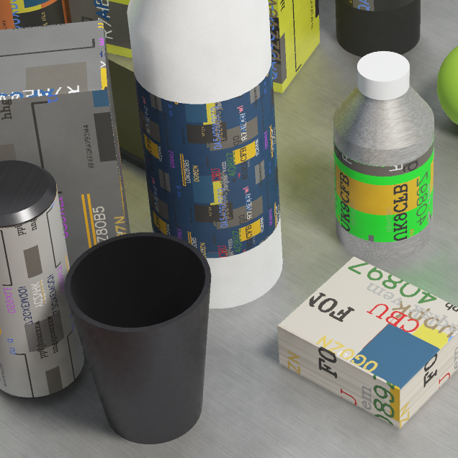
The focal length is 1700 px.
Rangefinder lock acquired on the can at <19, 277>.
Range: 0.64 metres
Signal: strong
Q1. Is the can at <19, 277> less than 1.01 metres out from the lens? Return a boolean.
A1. true

